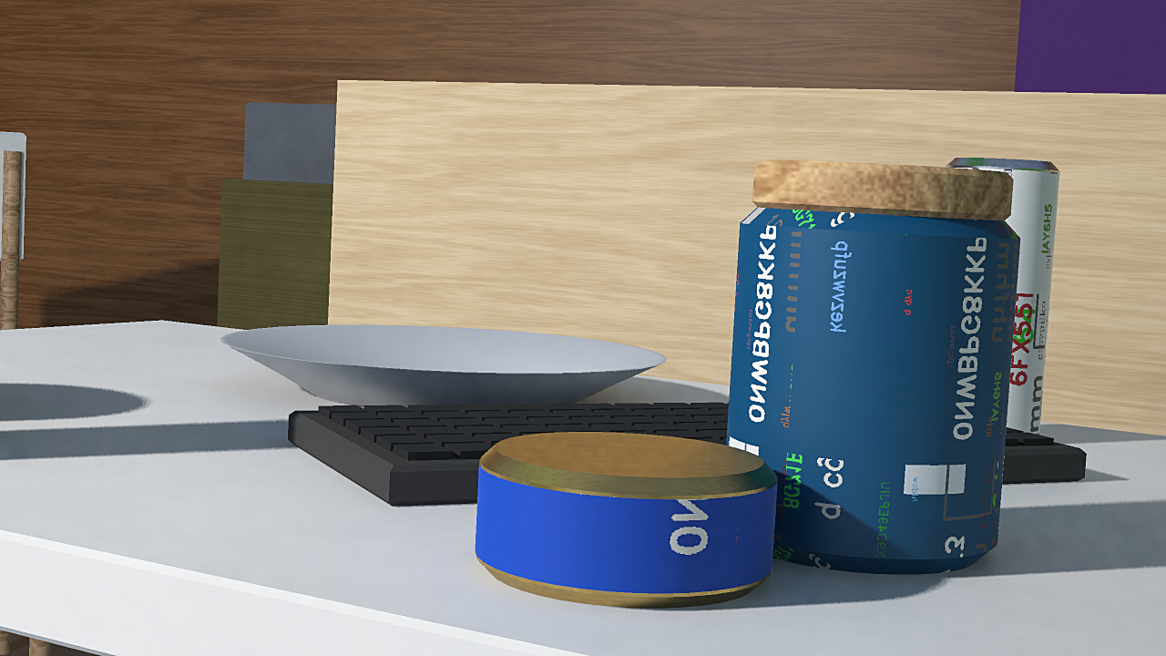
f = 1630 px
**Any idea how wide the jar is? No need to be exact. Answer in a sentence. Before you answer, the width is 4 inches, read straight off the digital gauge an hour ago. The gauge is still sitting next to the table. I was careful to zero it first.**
In reality, the jar is 4 inches wide.

